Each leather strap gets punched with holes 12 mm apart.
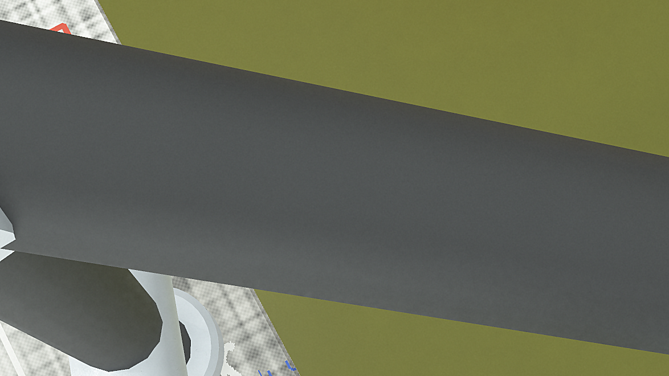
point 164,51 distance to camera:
1608 mm
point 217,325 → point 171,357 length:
128 mm
